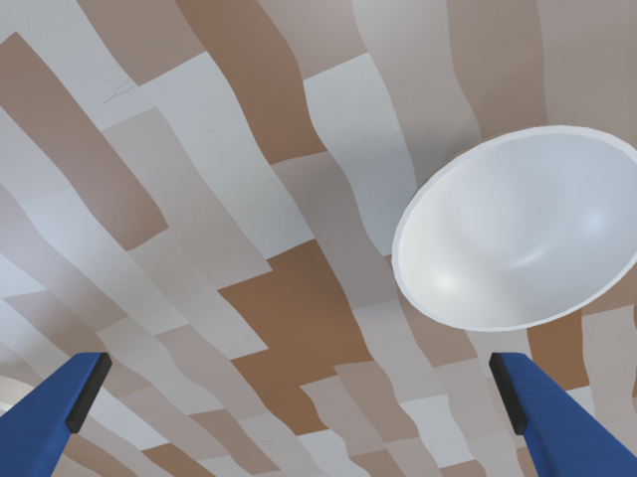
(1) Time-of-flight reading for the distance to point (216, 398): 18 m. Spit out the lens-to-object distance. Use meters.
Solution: 18 m can't be right. It looks like about 0.314 m.
